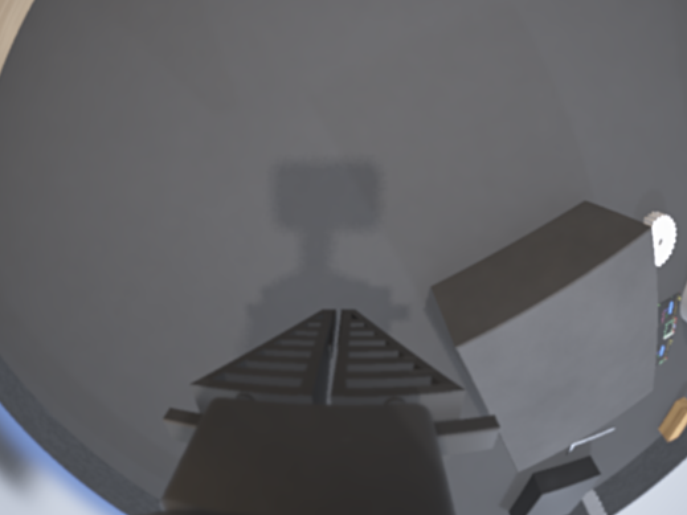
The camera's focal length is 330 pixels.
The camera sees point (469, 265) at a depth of 19 cm.
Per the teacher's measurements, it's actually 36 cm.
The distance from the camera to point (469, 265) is 36 cm.
